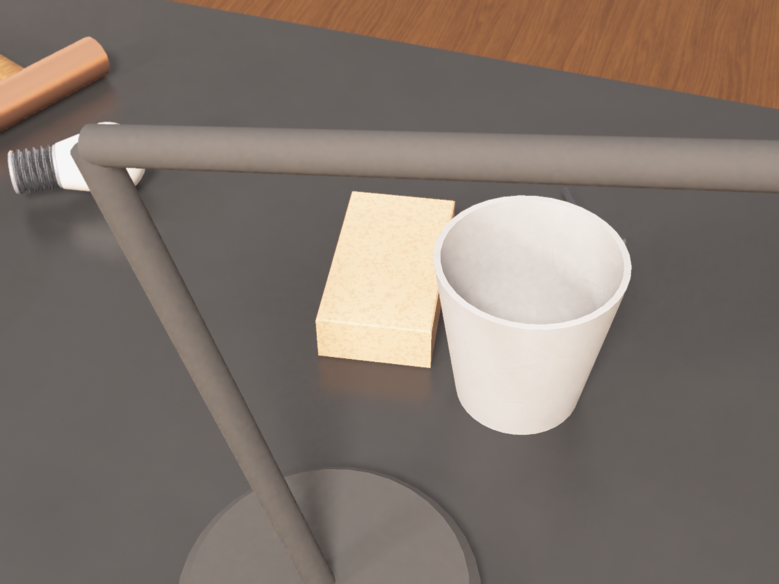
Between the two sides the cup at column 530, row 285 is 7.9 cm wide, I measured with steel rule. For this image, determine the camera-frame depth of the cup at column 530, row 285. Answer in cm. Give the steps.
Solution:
True span = 7.9 cm (your figure)
Edges: (435, 274), (601, 346)
Span in the image = sqrt((601 - 435)^2 + (346 - 274)^2) = 181 px
Focal length ≈ 1100 px
Distance = focal length * true span / span in the image = 1100 * 7.9 / 181 = 48.0 cm
